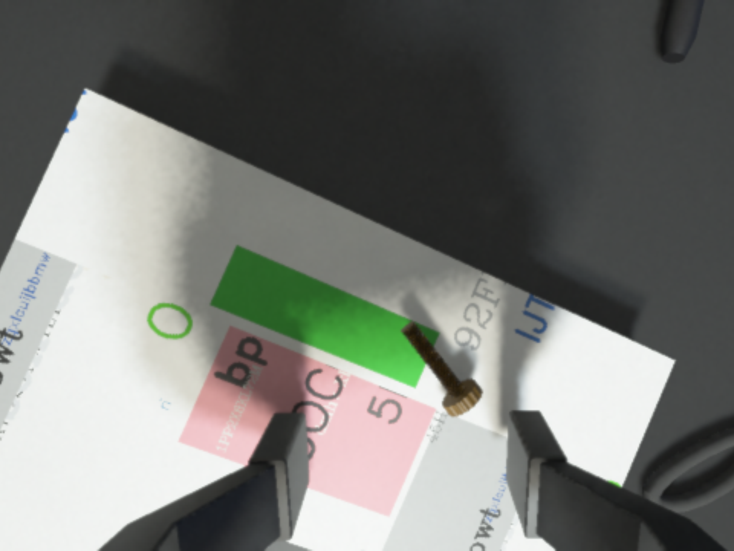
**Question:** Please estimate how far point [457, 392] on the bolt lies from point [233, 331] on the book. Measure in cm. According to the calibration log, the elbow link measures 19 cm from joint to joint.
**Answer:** 6

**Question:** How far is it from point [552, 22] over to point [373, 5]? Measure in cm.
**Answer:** 6

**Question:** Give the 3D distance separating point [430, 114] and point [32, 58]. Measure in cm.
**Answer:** 12

